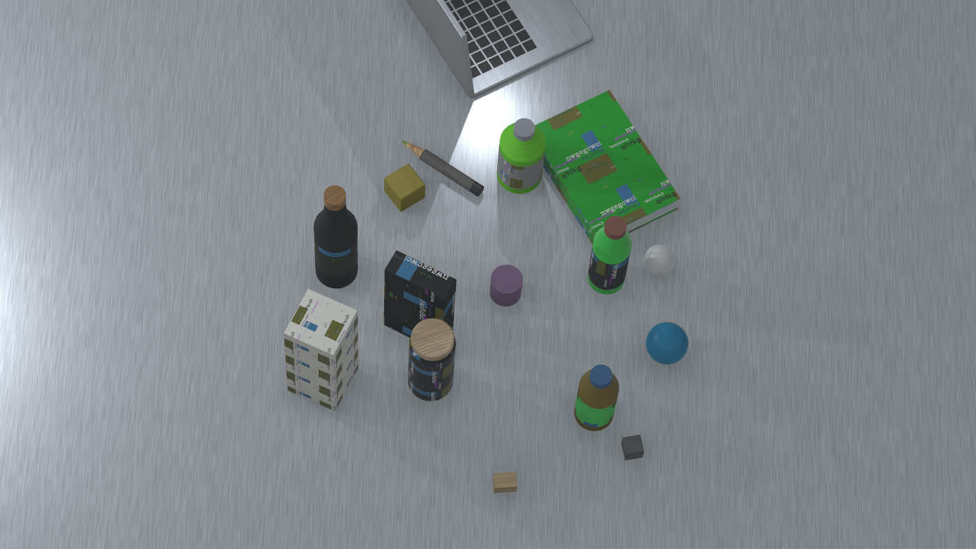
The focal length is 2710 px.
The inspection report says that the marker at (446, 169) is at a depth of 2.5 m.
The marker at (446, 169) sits 2.5 m from the camera.
